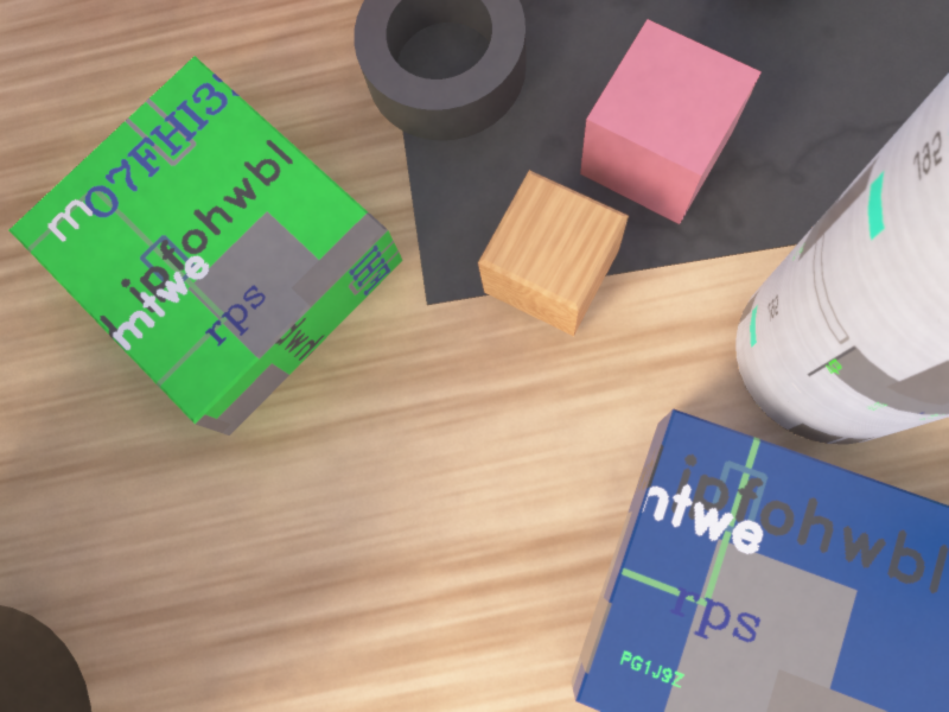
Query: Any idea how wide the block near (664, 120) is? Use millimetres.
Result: 35
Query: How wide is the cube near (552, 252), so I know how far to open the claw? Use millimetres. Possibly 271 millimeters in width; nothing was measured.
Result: 31
